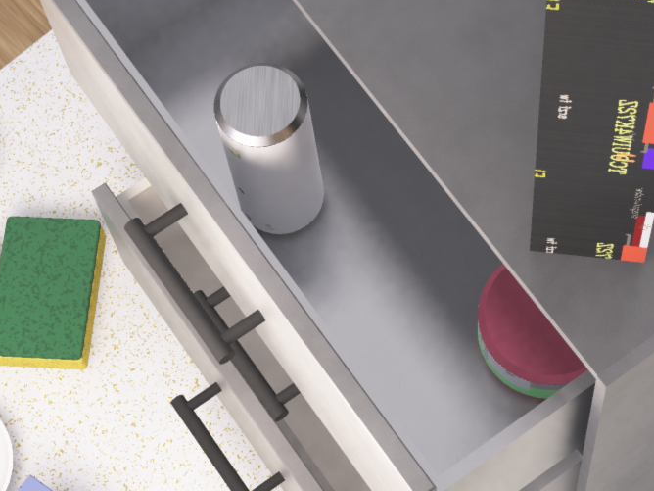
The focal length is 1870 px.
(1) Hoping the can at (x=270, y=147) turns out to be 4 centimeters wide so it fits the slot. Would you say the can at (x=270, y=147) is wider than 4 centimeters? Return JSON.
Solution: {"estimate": true}
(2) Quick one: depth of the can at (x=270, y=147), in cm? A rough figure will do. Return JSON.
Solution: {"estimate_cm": 105}
